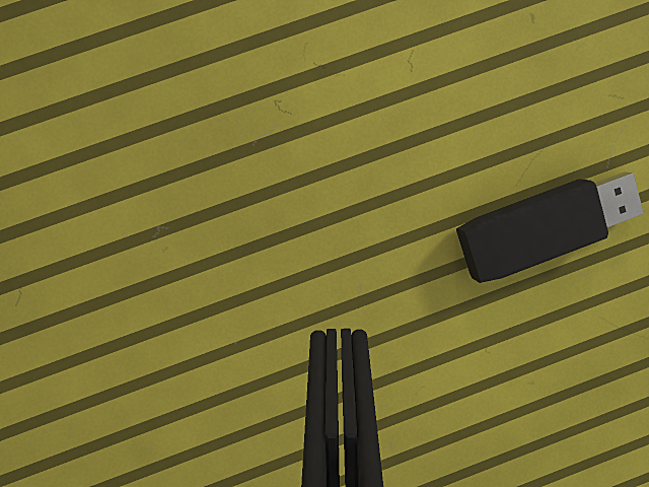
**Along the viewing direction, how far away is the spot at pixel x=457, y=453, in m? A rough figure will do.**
About 0.17 m

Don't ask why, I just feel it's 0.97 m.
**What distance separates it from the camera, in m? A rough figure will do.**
About 0.17 m

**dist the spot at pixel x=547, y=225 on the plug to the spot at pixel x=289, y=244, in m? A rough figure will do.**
About 0.07 m

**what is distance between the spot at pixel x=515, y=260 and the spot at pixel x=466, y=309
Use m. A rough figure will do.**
About 0.02 m

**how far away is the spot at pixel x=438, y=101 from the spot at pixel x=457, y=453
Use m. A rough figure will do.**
About 0.1 m

